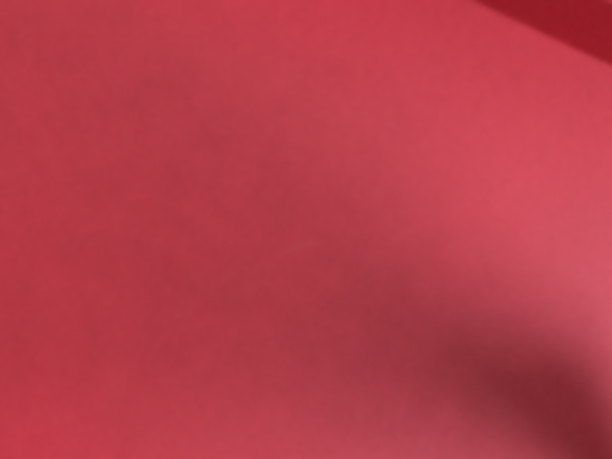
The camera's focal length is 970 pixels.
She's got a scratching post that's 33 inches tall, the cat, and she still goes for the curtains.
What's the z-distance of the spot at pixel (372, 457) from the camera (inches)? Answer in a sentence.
The spot at pixel (372, 457) is at a depth of 4.5 inches.
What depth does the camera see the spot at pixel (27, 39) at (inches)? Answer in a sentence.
The camera is separated from the spot at pixel (27, 39) by 4.2 inches.
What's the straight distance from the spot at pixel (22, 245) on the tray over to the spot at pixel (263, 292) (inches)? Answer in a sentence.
The spot at pixel (22, 245) on the tray and the spot at pixel (263, 292) are 1.1 inches apart.
